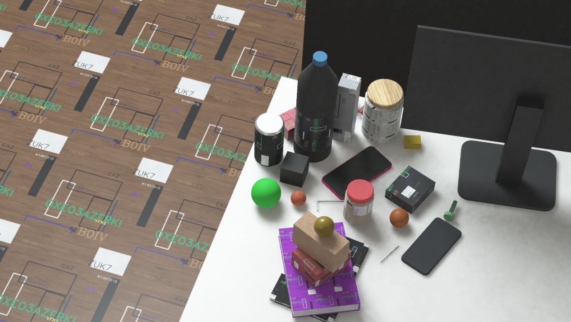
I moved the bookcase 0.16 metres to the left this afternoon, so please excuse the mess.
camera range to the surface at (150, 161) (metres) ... 3.85
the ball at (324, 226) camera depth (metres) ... 2.45
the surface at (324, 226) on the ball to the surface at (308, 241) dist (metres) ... 0.07
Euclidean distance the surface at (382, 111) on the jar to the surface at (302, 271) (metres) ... 0.43
